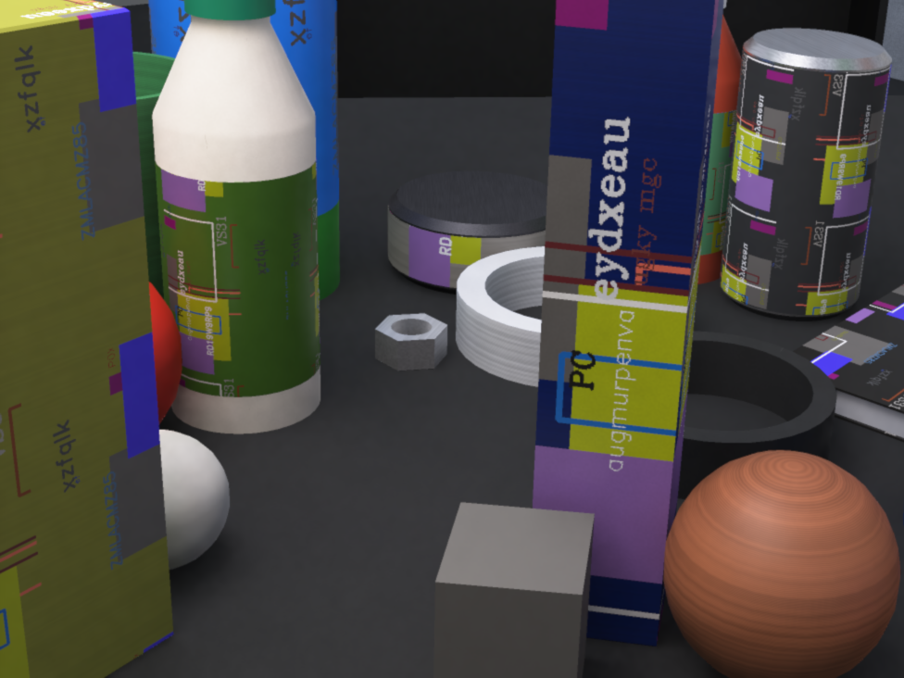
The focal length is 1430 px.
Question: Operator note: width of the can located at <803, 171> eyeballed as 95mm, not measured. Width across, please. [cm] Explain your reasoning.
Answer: Distance from the camera ≈ 64.2 cm
Endpoints: (731, 164), (874, 184)
Size in pixels = √((874 − 731)² + (184 − 164)²) = 144 px
Actual size = distance from the camera × size in pixels / focal length = 64.2 × 144 / 1430 = 6.5 cm
